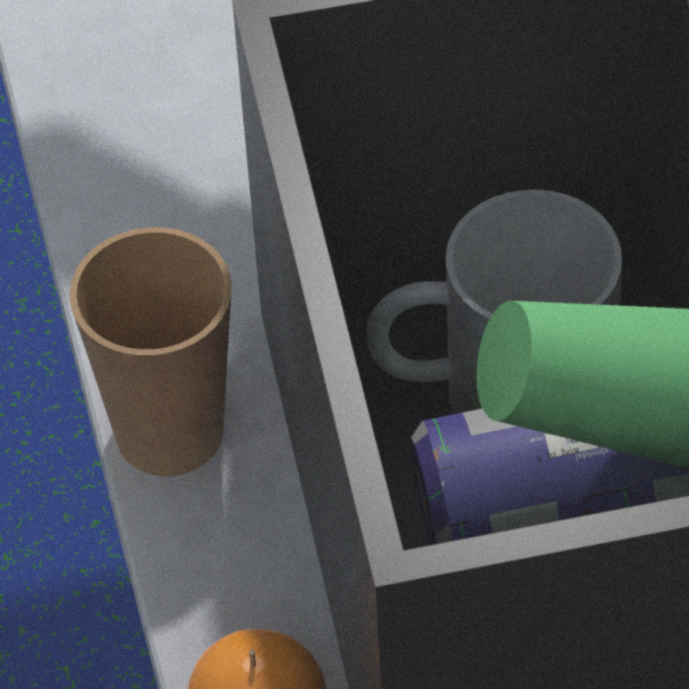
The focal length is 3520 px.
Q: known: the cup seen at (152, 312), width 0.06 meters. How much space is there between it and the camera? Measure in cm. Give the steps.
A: Physical size = 6.0 cm (given)
Edges: (93, 373), (228, 328)
Apparent size = sqrt((228 - 93)^2 + (373 - 328)^2) = 142 px
Distance from the camera = focal length * physical size / apparent size = 3520 * 6.0 / 142 = 148.7 cm
